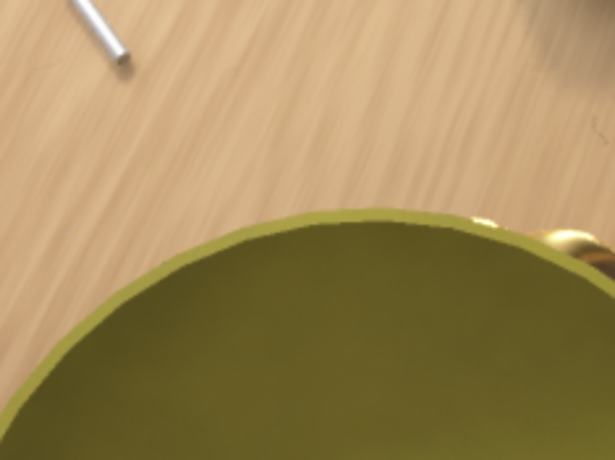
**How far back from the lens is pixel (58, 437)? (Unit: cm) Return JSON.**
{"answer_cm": 27.5}

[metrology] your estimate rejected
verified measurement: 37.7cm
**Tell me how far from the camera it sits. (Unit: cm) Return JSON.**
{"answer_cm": 37.7}

